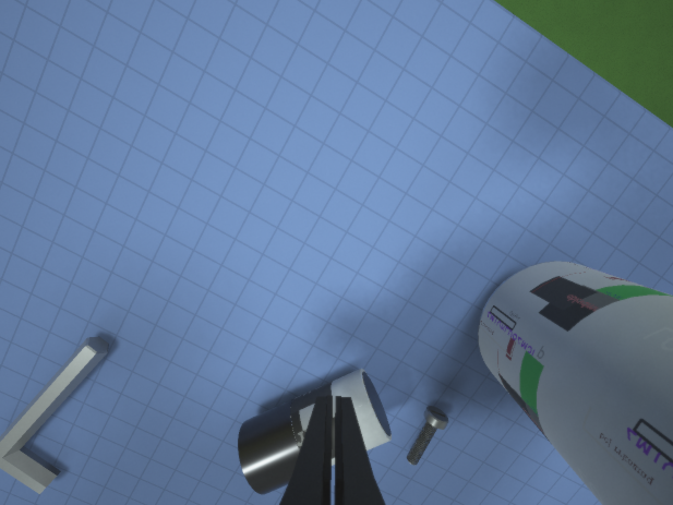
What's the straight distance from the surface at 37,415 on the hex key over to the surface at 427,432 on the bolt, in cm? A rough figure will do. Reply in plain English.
15 cm
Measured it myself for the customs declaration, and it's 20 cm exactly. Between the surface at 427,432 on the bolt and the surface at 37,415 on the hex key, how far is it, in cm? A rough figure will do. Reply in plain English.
20 cm
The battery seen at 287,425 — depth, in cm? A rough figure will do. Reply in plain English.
Depth: 16 cm.
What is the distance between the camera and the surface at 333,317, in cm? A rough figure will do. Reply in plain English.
The depth is 18 cm.
